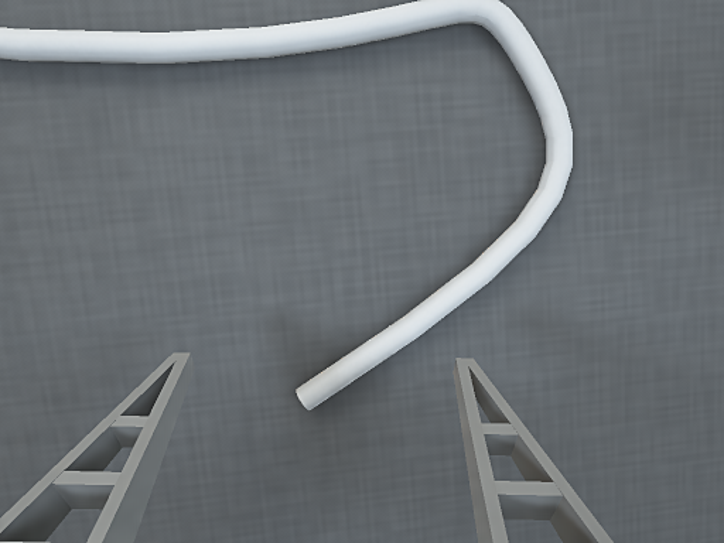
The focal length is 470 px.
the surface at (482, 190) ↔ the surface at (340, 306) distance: 5 centimetres
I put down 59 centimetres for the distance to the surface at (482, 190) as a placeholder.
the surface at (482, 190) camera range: 13 centimetres
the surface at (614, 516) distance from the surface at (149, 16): 19 centimetres
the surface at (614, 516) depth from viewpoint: 14 centimetres
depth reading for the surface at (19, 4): 11 centimetres
